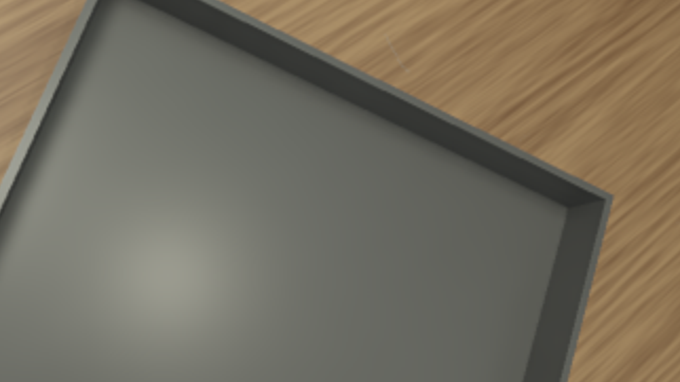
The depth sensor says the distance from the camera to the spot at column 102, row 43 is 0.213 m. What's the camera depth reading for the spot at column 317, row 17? 0.245 m
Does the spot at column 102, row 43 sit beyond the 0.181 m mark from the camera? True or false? true
